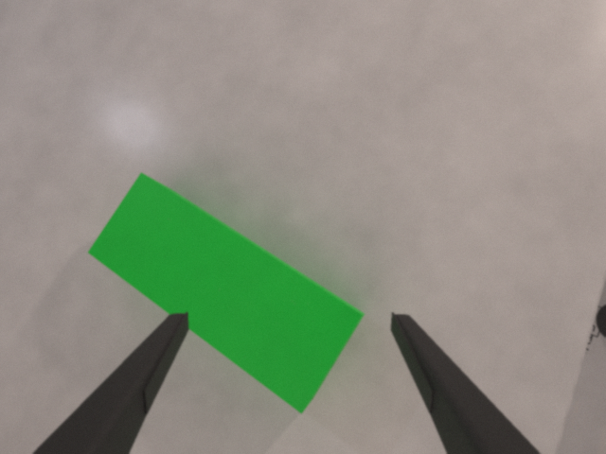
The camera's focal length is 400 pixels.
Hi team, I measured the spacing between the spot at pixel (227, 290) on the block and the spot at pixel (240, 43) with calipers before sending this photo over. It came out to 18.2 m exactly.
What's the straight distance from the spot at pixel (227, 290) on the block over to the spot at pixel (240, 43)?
About 18.2 cm, going by the photo. Is 18.2 m a typo?
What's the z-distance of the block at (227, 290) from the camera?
~22.2 cm
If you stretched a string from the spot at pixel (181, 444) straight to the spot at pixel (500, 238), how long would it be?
~22.6 cm
